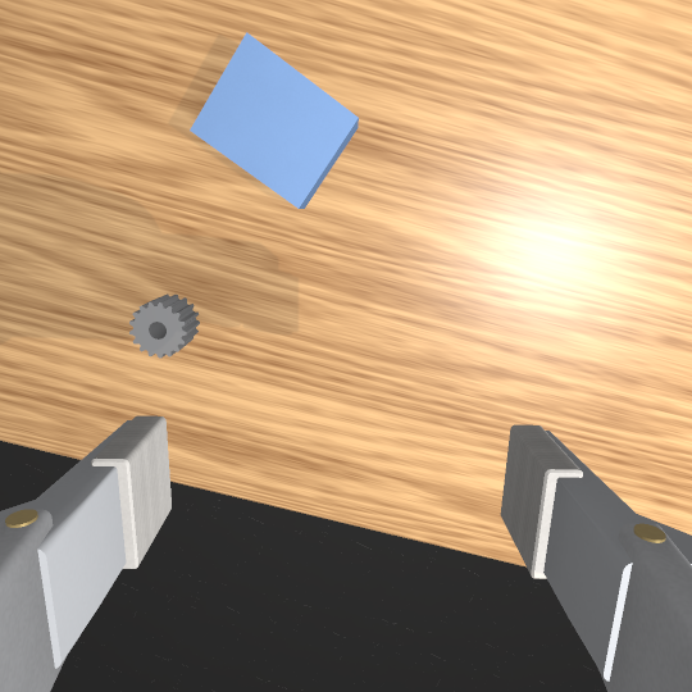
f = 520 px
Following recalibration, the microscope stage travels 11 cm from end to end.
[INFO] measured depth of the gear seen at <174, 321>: 24.4 cm
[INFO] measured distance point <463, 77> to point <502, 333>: 12.2 cm
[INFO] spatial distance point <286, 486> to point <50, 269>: 16.7 cm
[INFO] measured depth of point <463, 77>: 23.7 cm
